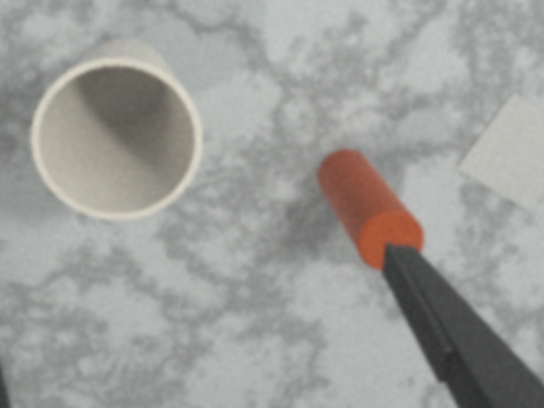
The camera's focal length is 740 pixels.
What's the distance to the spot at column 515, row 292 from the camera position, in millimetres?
486
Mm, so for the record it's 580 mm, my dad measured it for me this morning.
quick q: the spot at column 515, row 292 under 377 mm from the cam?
no
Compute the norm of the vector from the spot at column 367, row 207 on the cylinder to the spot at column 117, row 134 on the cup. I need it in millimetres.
160
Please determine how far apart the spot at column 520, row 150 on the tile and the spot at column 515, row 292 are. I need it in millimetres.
109
